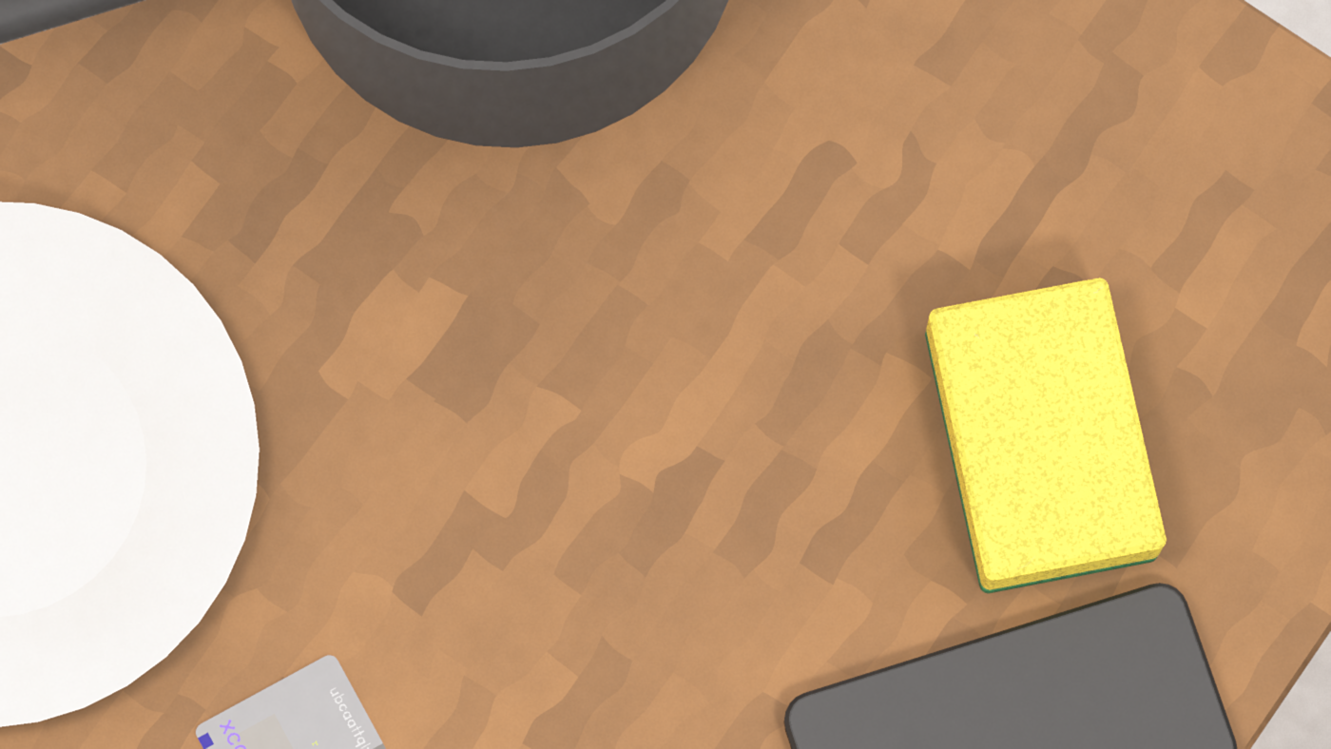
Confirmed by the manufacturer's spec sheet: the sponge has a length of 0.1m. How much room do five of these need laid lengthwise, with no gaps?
0.5m
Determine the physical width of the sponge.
about 0.07m
